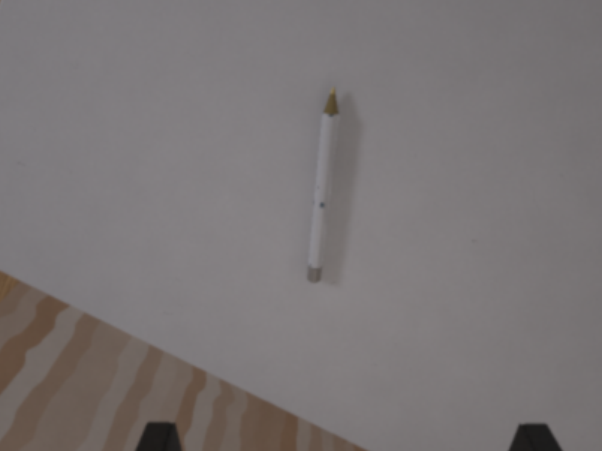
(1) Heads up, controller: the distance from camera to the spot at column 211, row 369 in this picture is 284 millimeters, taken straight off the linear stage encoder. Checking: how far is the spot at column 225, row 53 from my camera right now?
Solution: 201 millimeters
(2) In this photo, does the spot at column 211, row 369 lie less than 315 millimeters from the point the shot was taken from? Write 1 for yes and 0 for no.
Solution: 1
